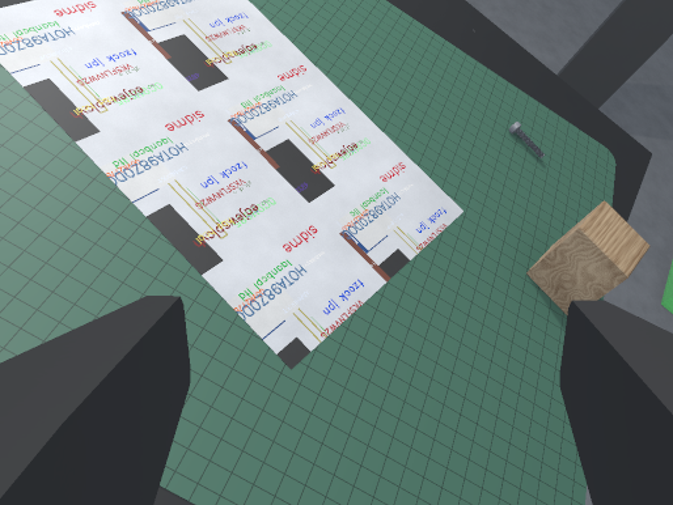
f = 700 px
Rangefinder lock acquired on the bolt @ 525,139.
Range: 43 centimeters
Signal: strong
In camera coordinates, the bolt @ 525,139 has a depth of 43 centimeters.
